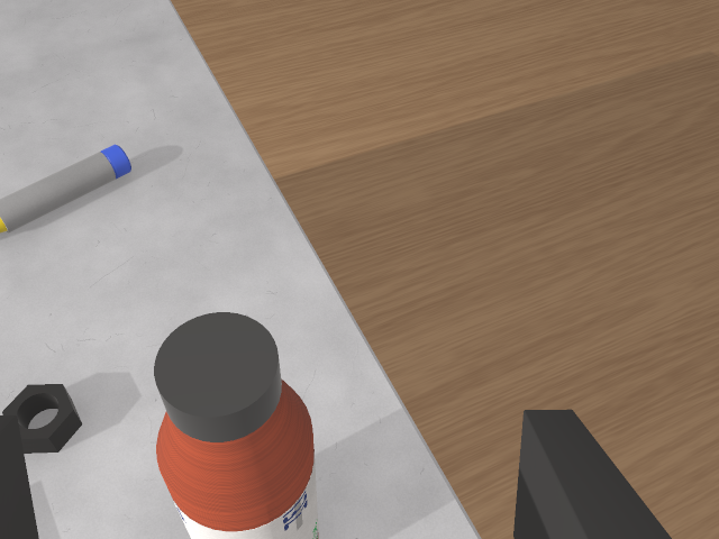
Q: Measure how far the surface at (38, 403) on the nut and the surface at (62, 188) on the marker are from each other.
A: 5.1 in
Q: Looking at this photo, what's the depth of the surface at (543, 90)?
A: 67.3 in
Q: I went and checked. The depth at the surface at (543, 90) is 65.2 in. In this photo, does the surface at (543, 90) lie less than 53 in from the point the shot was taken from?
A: no
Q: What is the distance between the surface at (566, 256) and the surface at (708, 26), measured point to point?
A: 40 in
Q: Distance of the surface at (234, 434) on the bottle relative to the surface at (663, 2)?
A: 84.7 in
